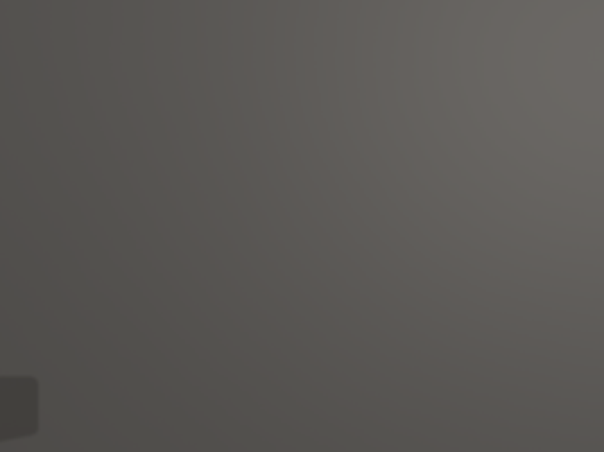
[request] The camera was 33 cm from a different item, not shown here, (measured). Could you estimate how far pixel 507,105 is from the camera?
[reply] About 24.1 cm from the camera.
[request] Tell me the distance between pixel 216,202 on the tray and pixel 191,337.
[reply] Somewhere around 3.2 cm.
